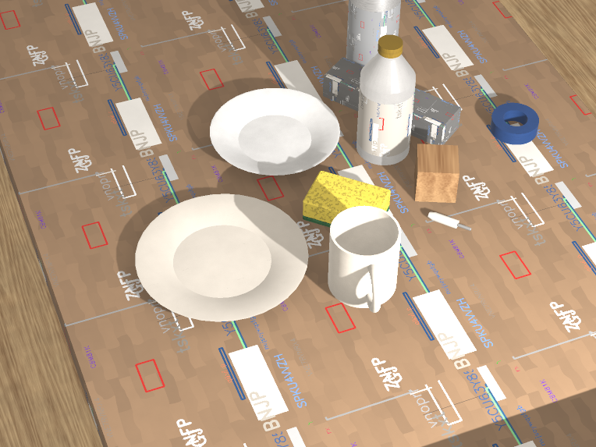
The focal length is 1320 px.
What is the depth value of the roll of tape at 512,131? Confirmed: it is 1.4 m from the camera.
1.4 m
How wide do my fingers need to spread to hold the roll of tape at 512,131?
roughly 0.05 m
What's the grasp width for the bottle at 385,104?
roughly 0.05 m
